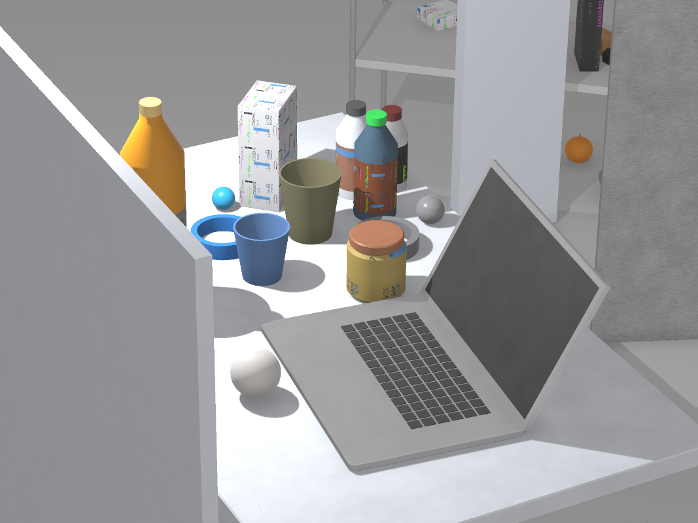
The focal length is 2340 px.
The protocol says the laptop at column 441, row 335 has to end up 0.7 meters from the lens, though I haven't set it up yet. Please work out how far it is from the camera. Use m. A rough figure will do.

3.2

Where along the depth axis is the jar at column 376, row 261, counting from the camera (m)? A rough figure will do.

3.2

